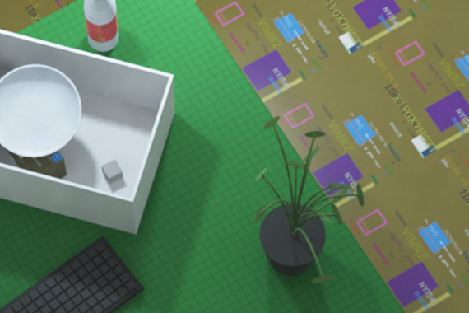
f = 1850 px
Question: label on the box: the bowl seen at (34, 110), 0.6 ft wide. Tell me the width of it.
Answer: 0.6 ft

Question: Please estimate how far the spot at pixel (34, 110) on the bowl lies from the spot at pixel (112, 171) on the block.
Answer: 0.6 ft

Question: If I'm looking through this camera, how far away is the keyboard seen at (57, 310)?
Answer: 11.8 ft

